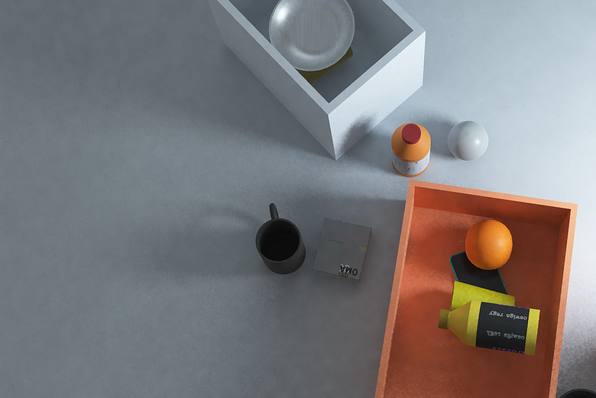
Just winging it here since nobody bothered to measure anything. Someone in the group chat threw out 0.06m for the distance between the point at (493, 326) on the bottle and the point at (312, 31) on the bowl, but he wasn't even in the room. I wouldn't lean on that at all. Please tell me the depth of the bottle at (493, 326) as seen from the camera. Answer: 1.58m
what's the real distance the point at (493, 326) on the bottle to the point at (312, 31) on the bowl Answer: 0.55m
